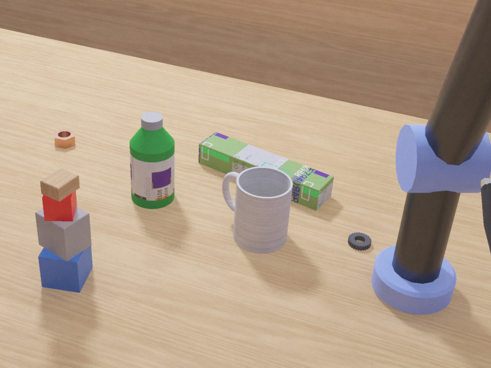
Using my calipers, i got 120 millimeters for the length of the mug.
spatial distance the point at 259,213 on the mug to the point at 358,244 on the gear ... 157 millimeters.
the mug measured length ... 120 millimeters.
